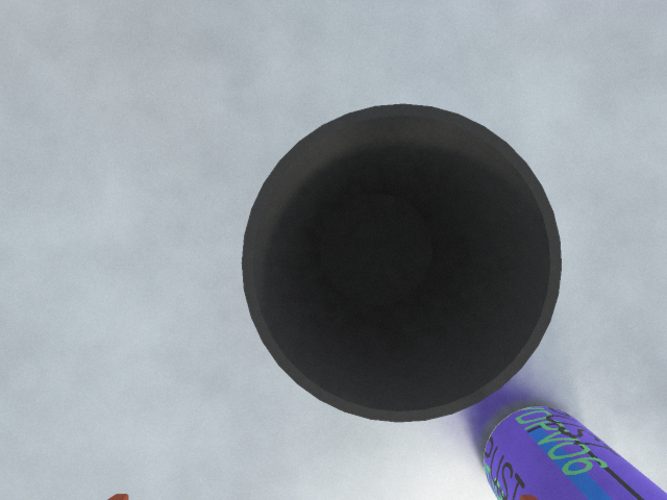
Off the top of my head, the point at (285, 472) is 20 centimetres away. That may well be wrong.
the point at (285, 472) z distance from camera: 25.4 centimetres
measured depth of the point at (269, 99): 24.7 centimetres
